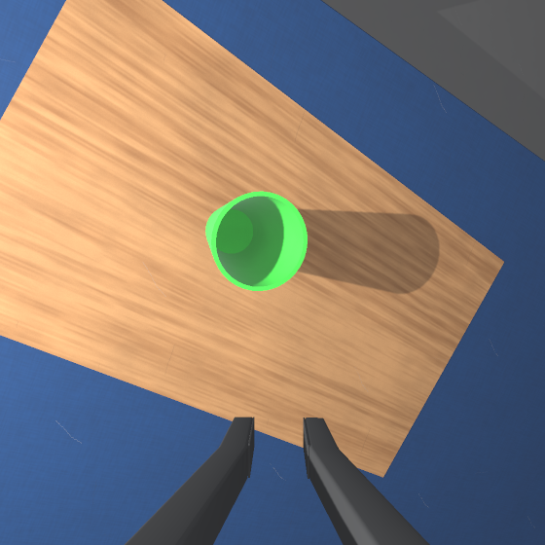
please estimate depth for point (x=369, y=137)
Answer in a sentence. The camera sees point (x=369, y=137) at a depth of 37.6 centimeters.
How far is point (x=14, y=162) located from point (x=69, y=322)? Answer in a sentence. Taking depth into account, point (x=14, y=162) and point (x=69, y=322) are 13.4 centimeters apart.
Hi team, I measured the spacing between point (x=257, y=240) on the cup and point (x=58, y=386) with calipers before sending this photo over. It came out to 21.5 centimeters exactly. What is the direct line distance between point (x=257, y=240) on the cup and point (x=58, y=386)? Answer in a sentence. From point (x=257, y=240) on the cup to point (x=58, y=386) it is 21.5 centimeters.
